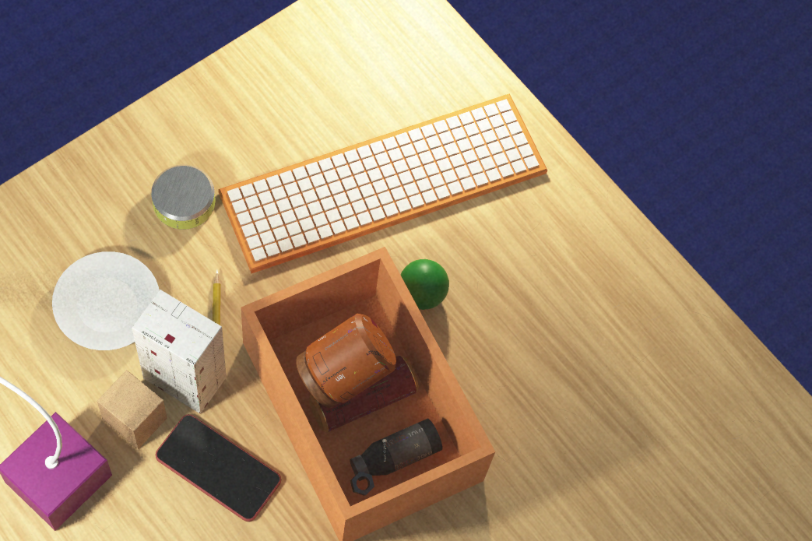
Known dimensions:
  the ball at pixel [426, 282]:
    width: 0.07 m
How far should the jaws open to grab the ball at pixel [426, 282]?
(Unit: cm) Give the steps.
Real size ≈ 7.0 cm (from the question)
So the width is 7.0 cm.
